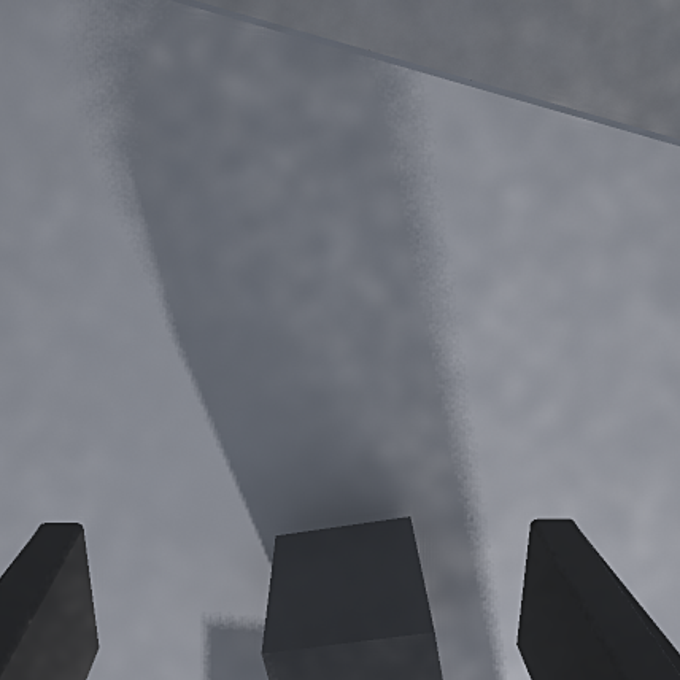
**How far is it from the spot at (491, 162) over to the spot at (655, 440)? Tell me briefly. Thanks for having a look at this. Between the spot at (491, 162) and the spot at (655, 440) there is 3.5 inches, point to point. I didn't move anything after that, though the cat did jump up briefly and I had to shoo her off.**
3.5 inches

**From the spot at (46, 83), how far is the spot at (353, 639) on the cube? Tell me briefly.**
Straight line: 5.7 inches.

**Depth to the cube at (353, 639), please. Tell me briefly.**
5.5 inches from the camera.

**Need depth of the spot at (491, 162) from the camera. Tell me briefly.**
5.5 inches from the camera.

